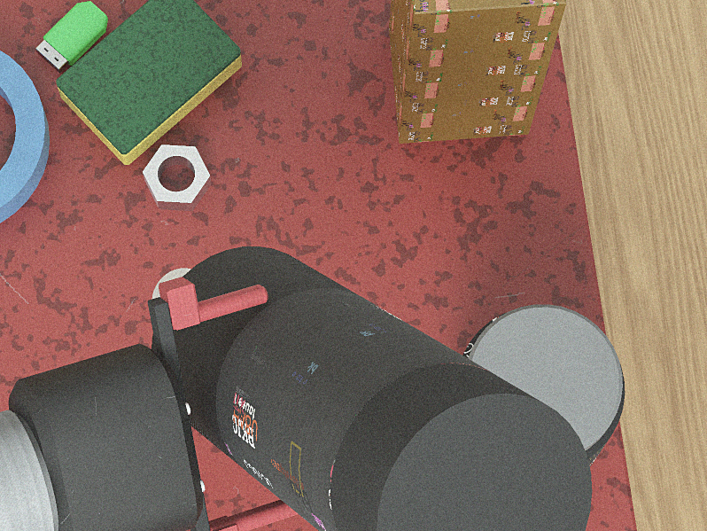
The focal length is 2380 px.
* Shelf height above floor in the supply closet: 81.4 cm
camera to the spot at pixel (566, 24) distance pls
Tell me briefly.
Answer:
About 230.3 cm.
